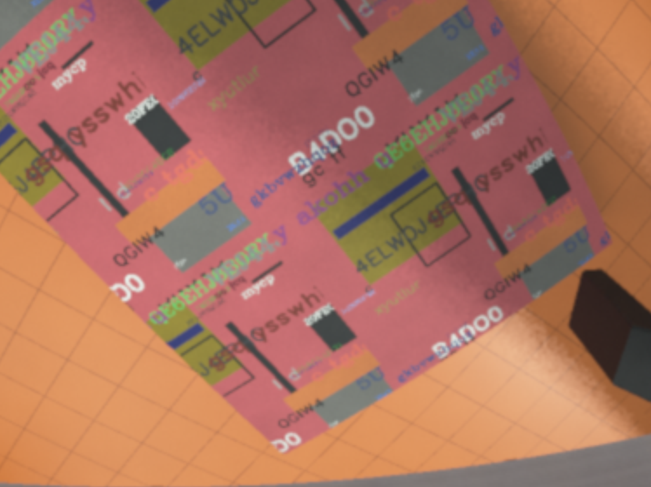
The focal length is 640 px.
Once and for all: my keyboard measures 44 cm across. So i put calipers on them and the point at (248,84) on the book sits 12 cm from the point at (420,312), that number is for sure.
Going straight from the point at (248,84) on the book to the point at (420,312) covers 12 cm.
